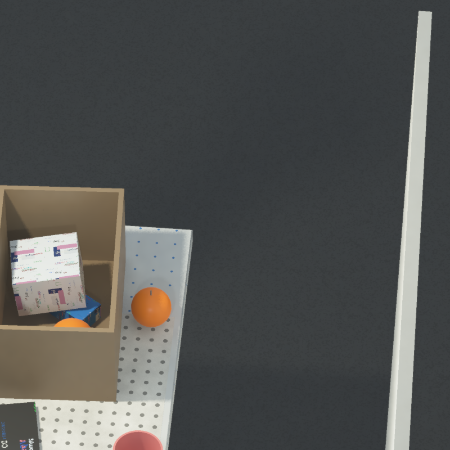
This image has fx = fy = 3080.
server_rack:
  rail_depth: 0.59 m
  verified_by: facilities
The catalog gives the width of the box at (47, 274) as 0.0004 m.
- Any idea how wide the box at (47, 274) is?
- That 0.0004 m doesn't fit this picture. I'd estimate 0.11 m.
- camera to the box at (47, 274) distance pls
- Around 4.89 m
